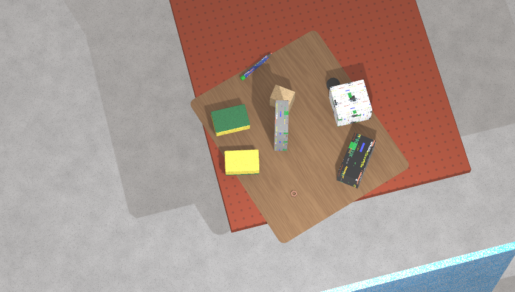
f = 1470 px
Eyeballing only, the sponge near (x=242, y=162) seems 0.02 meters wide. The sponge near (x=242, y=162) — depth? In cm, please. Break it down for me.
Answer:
True size ≈ 6.8 cm
Edges: (241, 150), (242, 174)
Size in the image = √((242 - 241)² + (174 - 150)²) = 24 px
Distance = focal length × true size / size in the image = 1470 × 6.8 / 24 = 416.5 cm
